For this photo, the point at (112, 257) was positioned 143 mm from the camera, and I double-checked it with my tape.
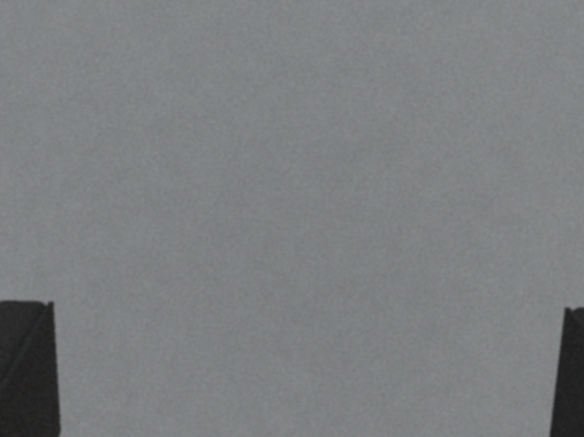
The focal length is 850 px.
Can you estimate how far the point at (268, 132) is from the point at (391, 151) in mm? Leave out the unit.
20
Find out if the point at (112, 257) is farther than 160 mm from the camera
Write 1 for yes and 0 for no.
0
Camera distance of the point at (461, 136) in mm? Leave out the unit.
139
